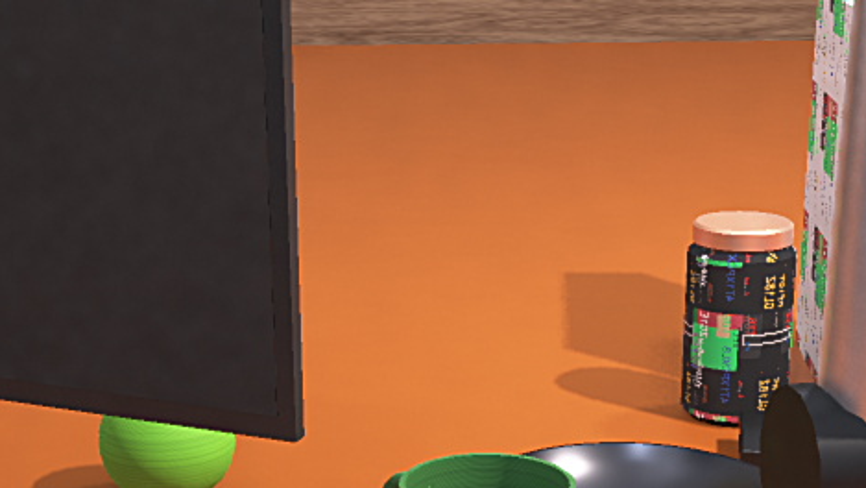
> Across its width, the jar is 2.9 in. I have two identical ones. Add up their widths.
5.8 in.
